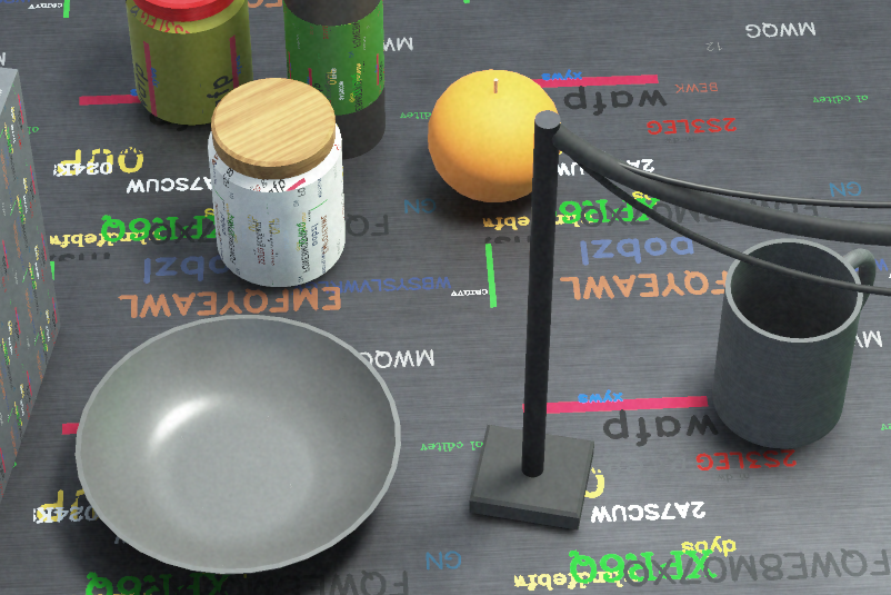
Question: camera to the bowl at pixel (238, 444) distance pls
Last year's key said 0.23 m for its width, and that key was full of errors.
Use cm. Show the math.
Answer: Physical size ≈ 17.9 cm
Opposite edges: (76, 444), (400, 444)
Size in pixels = 400 - 76 = 324 px
Focal length ≈ 2640 px
Distance = focal length · physical size / size in pixels = 2640 · 17.9 / 324 = 145.9 cm
